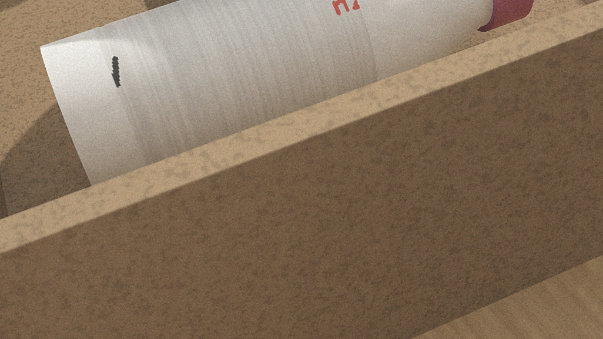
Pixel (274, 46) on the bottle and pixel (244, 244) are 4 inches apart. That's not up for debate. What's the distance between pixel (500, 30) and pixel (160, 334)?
8.3 inches.

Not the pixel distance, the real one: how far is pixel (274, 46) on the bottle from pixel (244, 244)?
4 inches.

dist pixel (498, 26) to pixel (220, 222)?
7 inches.

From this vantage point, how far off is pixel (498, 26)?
12.9 inches.

